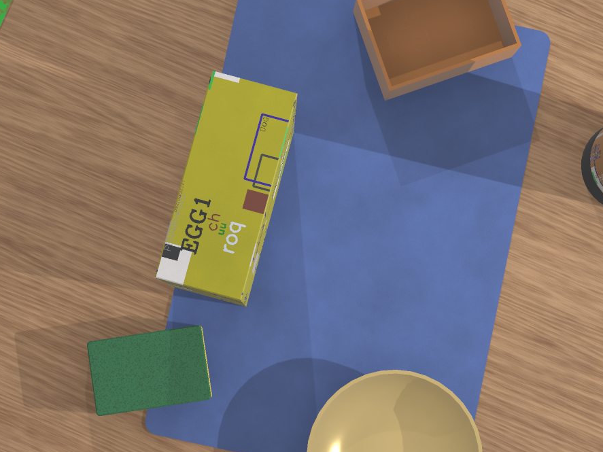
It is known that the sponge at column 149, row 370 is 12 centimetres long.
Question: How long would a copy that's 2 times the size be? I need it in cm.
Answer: 24

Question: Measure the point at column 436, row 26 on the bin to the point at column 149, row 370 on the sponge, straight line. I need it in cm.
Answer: 47.6

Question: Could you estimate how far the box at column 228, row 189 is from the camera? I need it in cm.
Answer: 148.4

